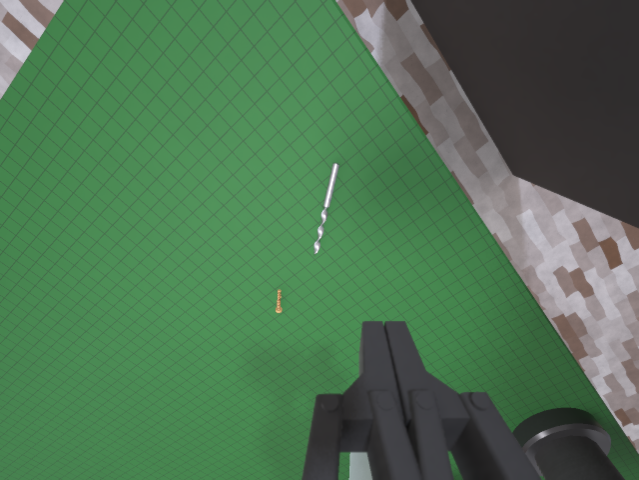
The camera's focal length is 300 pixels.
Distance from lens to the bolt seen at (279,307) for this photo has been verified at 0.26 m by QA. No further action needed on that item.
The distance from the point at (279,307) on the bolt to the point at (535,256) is 1.37 m.
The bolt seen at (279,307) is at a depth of 0.26 m.
